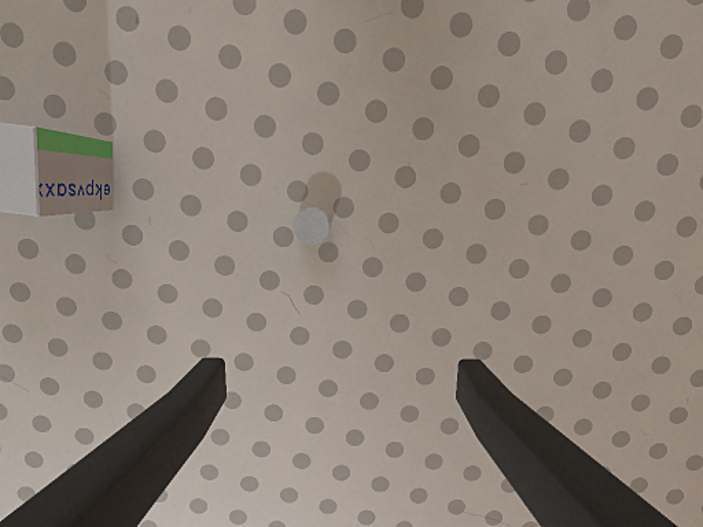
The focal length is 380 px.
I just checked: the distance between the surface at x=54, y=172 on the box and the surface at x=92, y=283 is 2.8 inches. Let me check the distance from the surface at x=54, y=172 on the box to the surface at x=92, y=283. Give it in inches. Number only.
2.8
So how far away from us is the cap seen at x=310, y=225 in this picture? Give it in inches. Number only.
7.3
